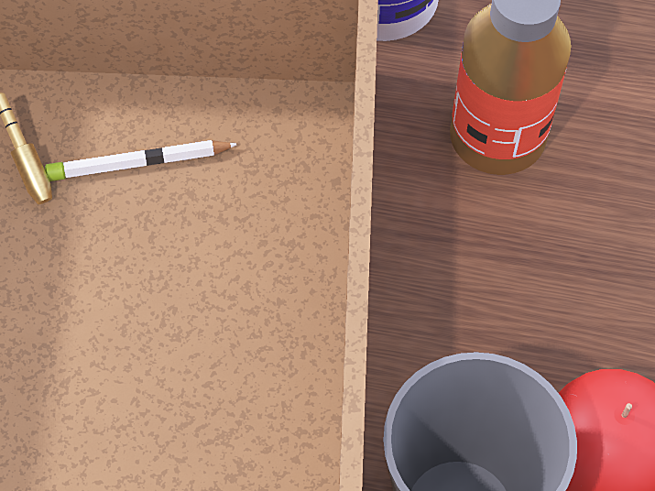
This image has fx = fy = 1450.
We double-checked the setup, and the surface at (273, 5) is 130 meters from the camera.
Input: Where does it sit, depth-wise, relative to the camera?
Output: Roughly 0.708 meters. The 130 meters figure must have the wrong number or unit.
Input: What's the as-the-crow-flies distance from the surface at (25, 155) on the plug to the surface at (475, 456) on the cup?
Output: roughly 0.266 meters
